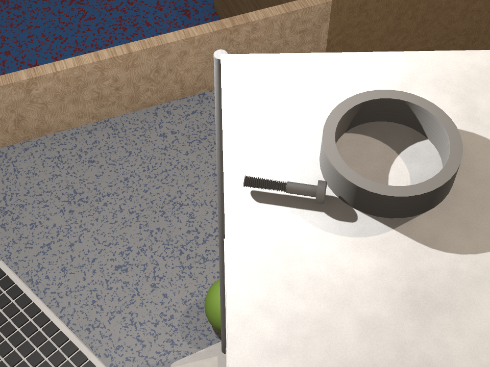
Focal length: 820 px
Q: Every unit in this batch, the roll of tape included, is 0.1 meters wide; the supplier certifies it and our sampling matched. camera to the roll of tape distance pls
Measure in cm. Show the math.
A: Actual span = 10.0 cm (as stated)
Edge pixels: (322, 137), (457, 170)
Span in the image = √((457 - 322)² + (170 - 137)²) = 139 px
Distance = focal length · actual span / span in the image = 820 · 10.0 / 139 = 59.0 cm
